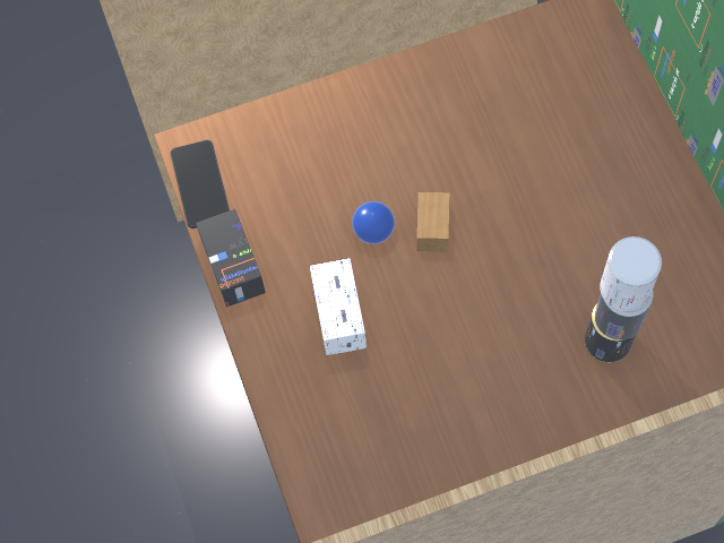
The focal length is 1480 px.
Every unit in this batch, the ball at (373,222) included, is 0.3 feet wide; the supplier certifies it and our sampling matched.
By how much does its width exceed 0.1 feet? 0.2 feet
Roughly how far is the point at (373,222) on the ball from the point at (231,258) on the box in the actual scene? ~1 foot
